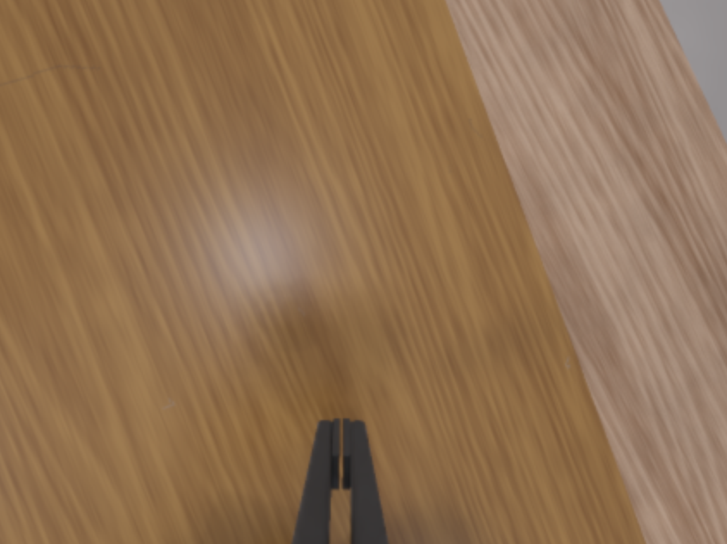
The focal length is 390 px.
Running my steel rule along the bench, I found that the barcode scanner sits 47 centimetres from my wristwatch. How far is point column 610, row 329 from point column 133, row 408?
19.8 centimetres
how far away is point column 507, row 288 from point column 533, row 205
3.8 centimetres
